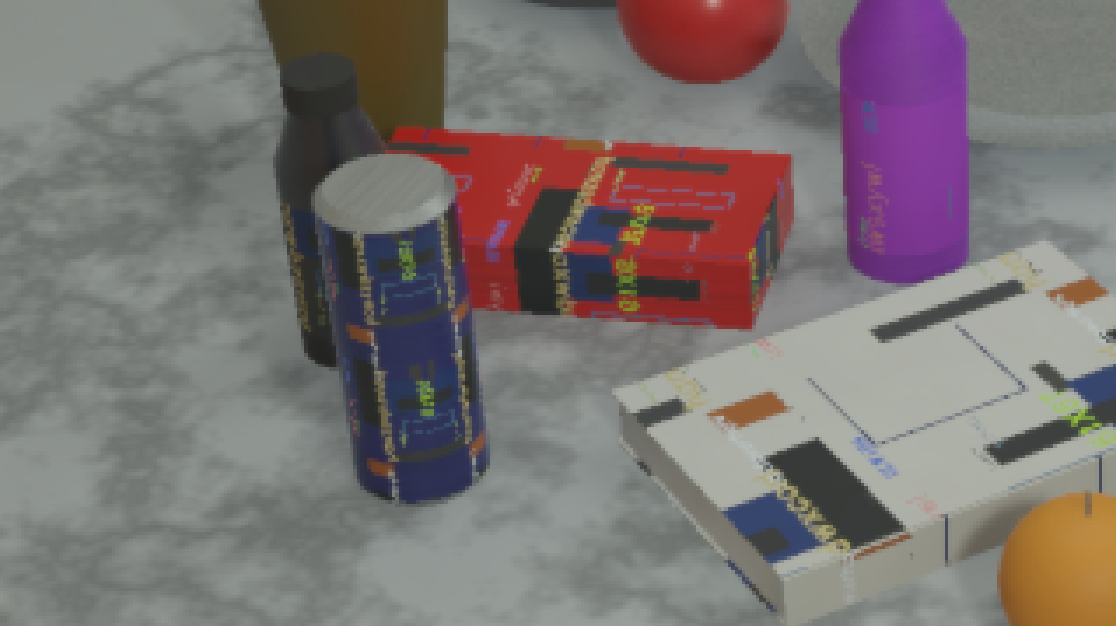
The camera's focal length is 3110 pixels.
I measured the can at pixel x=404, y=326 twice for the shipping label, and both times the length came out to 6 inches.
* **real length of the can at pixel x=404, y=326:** 6 inches
